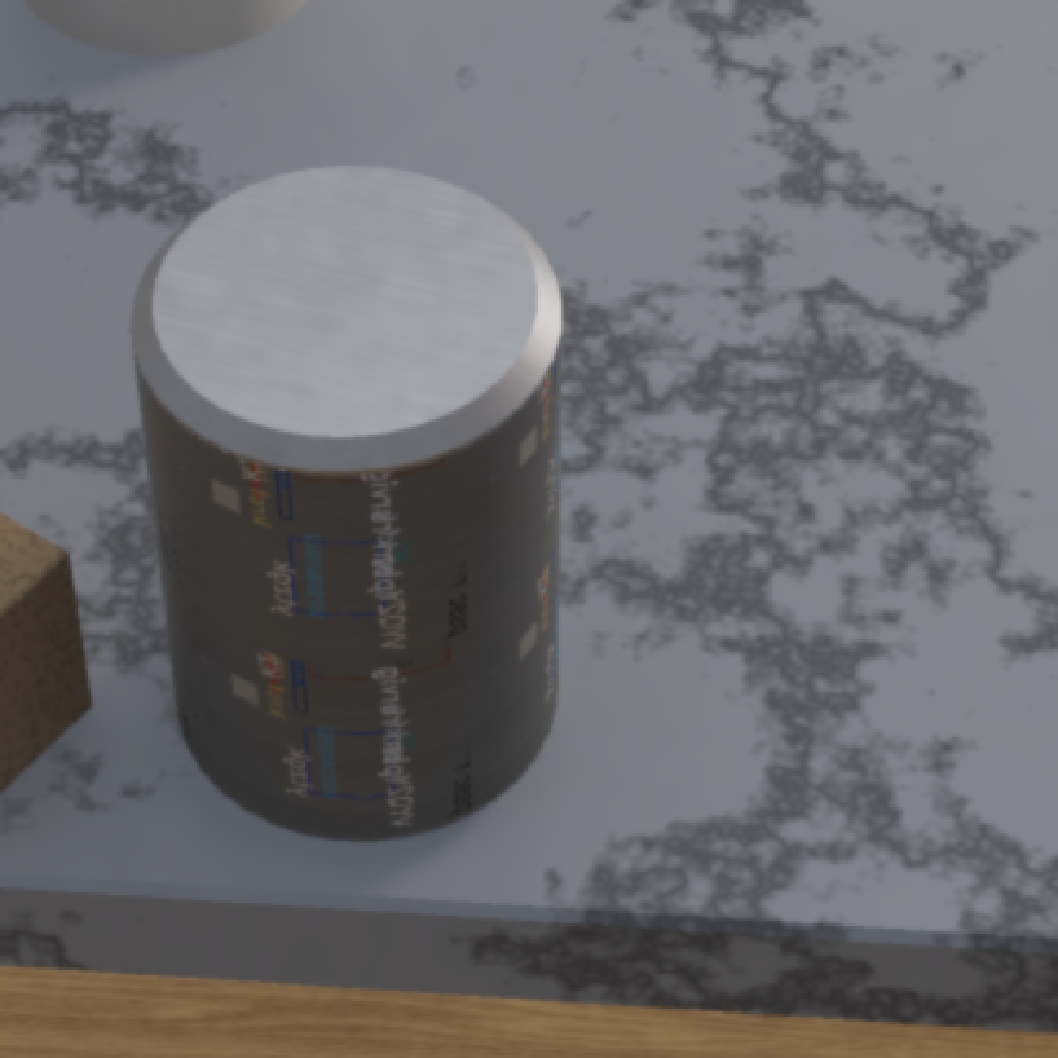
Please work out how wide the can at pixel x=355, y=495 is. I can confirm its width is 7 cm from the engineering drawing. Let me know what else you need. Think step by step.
Physical span ≈ 7.0 cm, as given
No estimate is needed, so the answer is 7.0 cm.
